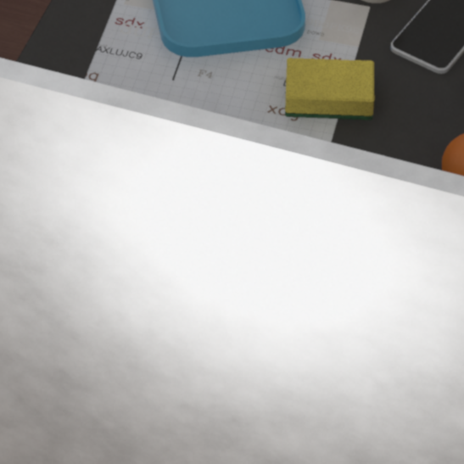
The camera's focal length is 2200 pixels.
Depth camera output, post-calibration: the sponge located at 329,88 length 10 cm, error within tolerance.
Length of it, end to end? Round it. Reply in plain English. The longest visible dimension of the sponge located at 329,88 is 10 cm.
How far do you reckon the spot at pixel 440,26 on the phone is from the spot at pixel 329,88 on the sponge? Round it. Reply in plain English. The vector from the spot at pixel 440,26 on the phone to the spot at pixel 329,88 on the sponge has a length of 19 cm.
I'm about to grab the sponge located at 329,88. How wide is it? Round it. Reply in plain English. The sponge located at 329,88 has a width of 7 cm.
